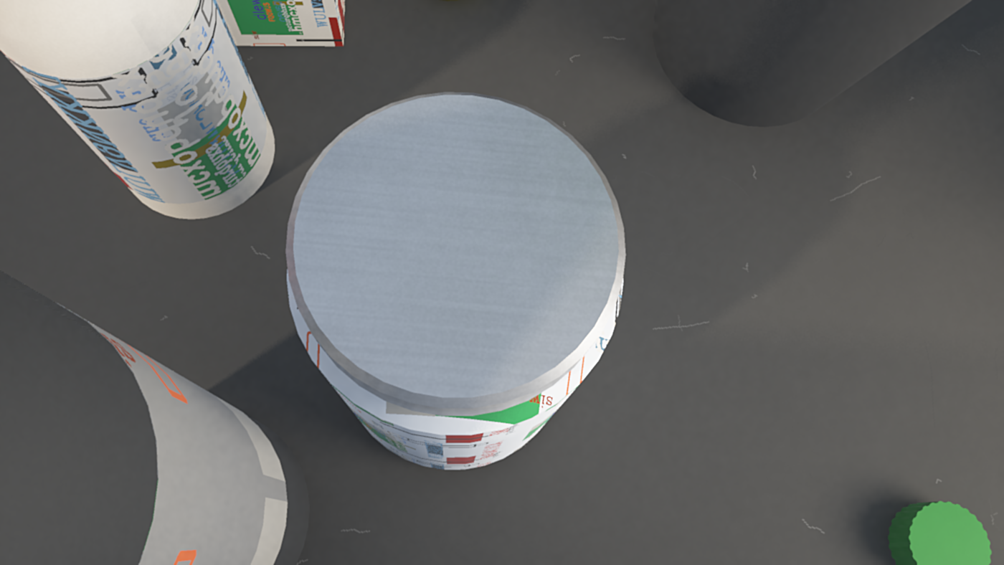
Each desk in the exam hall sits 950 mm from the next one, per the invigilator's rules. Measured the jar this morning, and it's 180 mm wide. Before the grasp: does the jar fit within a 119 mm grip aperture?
no
